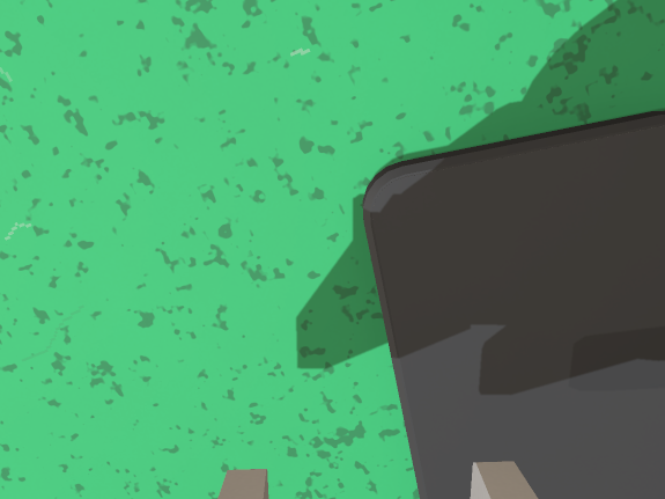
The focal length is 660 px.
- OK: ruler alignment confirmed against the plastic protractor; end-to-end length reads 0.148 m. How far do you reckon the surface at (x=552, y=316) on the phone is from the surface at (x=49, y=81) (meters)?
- 0.123 m
